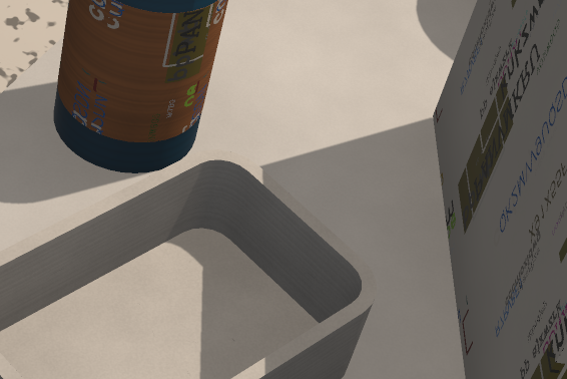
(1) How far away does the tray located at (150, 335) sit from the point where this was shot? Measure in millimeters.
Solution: 476
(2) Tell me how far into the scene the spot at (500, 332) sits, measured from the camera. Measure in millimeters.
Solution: 465
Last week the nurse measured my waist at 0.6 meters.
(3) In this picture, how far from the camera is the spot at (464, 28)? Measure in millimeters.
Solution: 625
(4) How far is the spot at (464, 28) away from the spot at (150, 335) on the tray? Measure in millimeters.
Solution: 218
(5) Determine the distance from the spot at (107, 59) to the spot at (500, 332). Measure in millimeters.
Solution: 152
